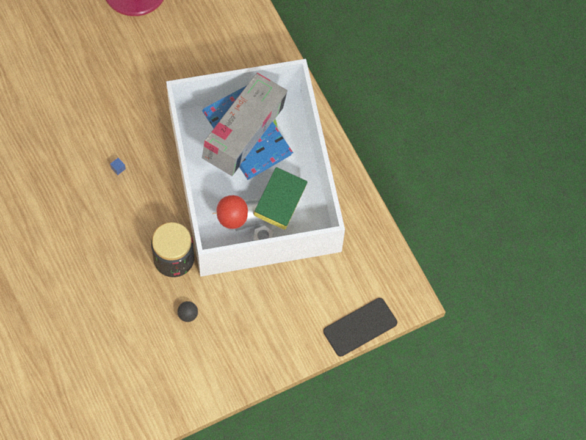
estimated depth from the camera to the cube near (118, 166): 3.21 m
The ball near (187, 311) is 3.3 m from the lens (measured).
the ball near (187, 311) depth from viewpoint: 3.3 m
